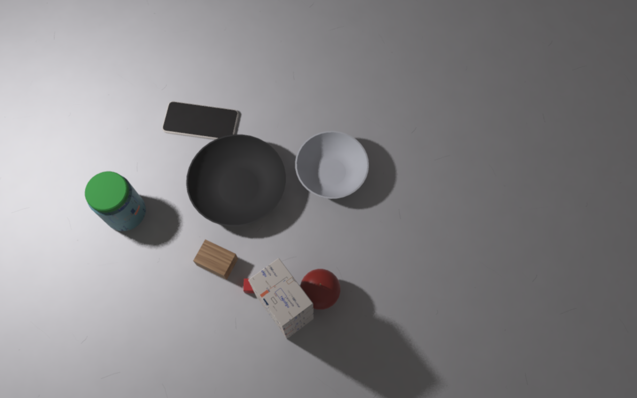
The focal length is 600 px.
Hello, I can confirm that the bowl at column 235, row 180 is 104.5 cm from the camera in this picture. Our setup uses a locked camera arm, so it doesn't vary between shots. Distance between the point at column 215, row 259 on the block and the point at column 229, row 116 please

~27.2 cm

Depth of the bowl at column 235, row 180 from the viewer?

104.5 cm

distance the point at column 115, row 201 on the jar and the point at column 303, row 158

~31.7 cm

